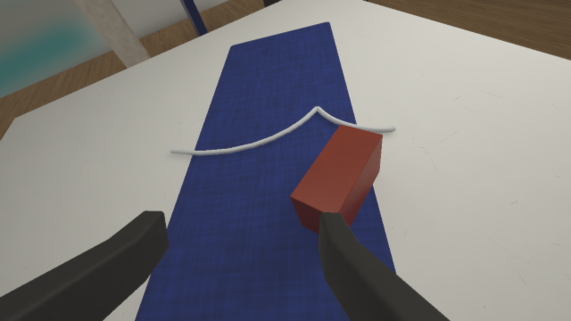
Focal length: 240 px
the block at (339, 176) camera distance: 195 millimetres
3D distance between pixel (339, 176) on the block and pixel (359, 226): 59 millimetres
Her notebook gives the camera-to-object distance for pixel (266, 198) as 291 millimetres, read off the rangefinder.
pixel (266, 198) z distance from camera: 291 millimetres
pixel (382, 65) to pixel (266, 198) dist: 301 millimetres
